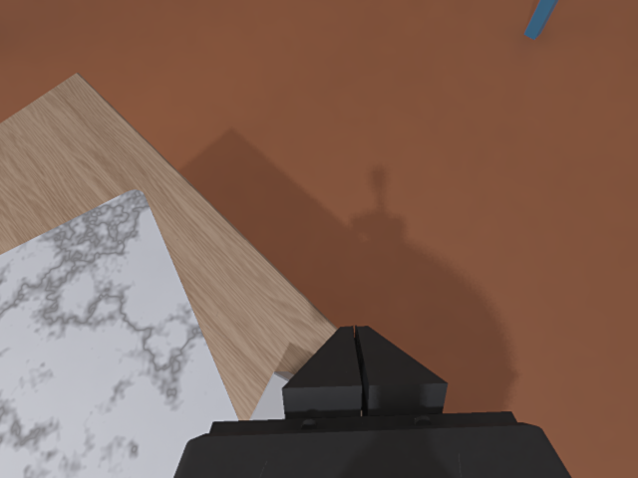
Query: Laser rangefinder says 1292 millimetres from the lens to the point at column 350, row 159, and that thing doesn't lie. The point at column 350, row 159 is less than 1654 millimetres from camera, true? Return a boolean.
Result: True
